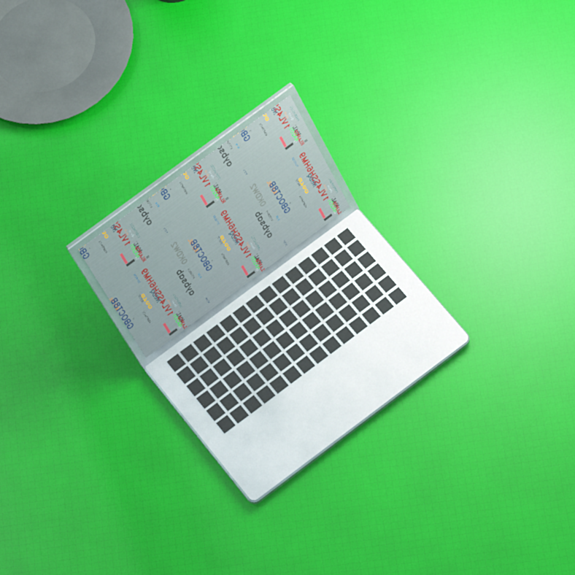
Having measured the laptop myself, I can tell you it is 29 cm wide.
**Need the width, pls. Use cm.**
29 centimeters

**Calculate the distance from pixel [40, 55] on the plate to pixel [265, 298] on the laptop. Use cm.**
about 40 centimeters

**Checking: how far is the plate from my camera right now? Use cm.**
about 278 centimeters

